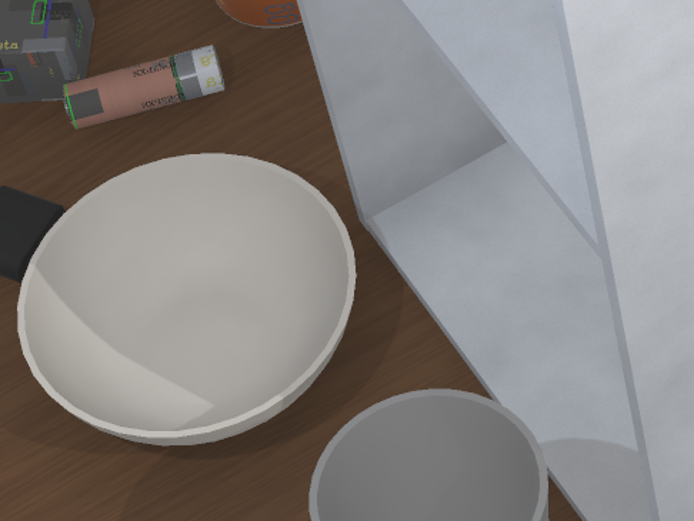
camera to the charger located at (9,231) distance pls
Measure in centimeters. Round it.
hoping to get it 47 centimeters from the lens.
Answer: 144
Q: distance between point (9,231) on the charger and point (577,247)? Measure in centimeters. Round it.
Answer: 25
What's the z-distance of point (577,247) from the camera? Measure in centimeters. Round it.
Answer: 140
